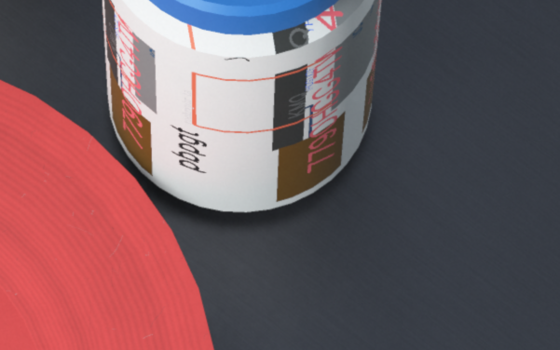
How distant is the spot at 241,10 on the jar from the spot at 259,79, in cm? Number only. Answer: 3.4
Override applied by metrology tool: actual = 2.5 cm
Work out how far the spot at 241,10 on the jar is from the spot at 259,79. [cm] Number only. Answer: 2.5
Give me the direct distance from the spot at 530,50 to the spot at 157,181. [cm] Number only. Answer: 9.2
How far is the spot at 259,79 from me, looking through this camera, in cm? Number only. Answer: 72.6
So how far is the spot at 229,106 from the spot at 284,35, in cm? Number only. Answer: 2.8
